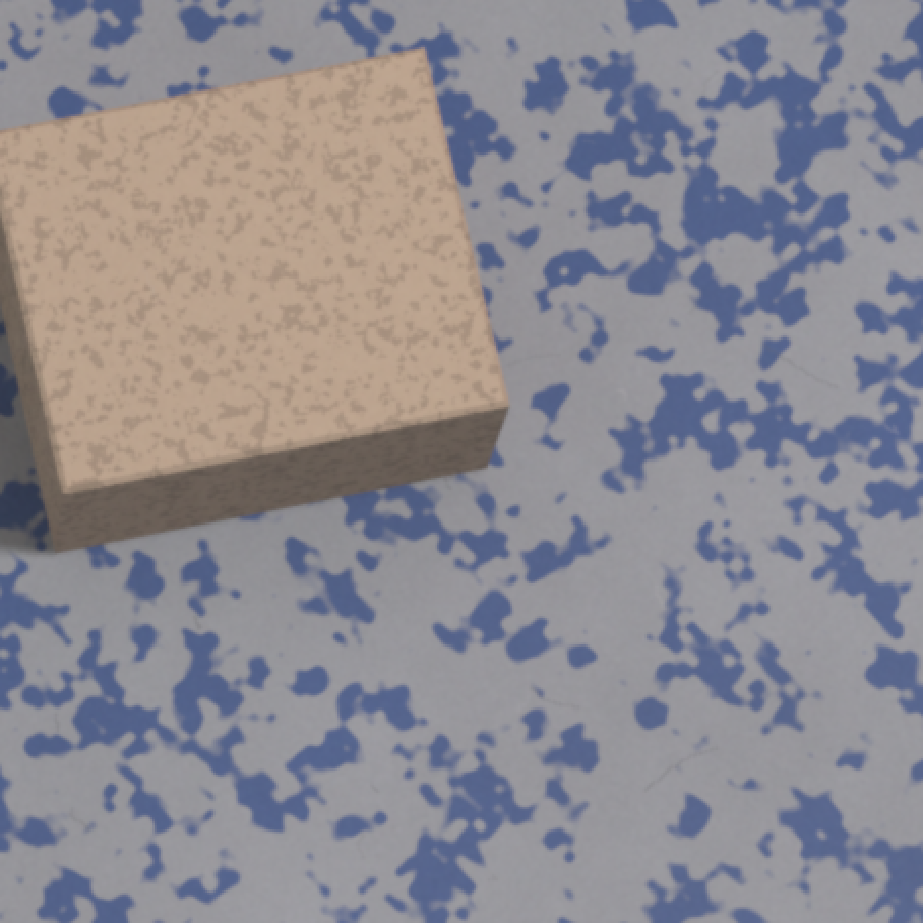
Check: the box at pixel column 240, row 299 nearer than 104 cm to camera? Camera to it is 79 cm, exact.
Yes.
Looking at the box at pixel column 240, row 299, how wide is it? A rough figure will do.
Approximately 6 cm.
